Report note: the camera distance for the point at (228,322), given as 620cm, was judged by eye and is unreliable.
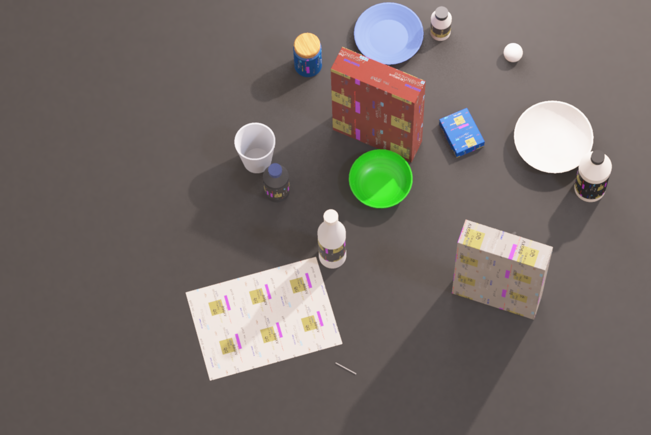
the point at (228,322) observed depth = 450cm.
